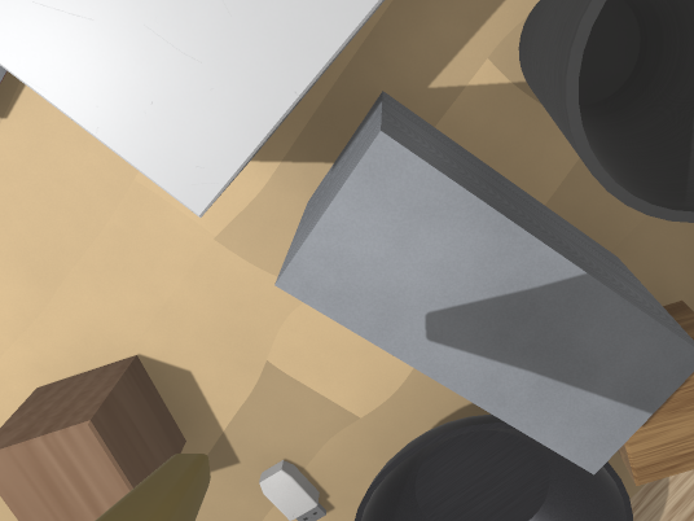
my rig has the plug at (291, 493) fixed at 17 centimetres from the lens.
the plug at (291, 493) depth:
17 centimetres
